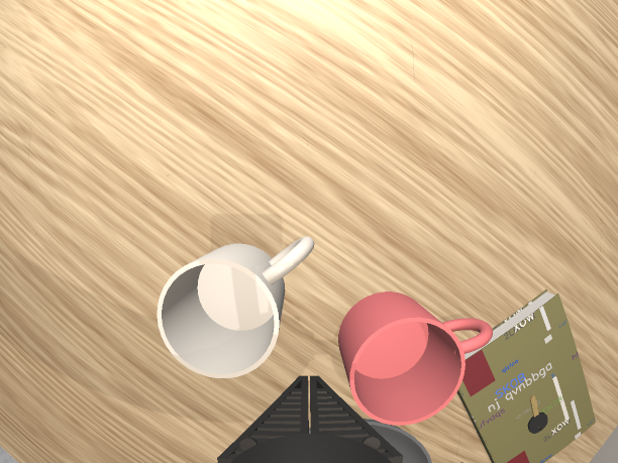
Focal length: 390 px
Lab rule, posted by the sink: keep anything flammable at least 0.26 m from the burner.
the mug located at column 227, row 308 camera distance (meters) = 0.31
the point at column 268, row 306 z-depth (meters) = 0.31
